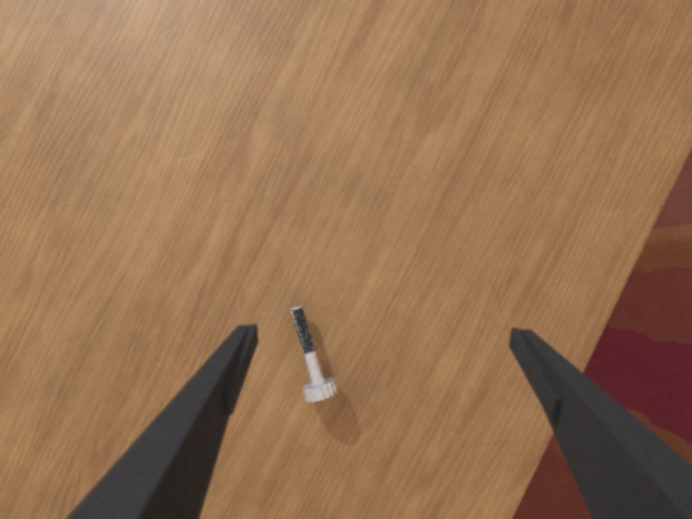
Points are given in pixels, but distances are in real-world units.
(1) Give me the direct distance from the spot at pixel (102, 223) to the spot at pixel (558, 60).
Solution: 28.2 cm
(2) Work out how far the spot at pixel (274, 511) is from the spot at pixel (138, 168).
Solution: 21.3 cm
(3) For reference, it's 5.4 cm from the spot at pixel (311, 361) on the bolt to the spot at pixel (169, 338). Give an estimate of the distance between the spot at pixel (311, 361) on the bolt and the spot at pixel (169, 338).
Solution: 5.4 cm
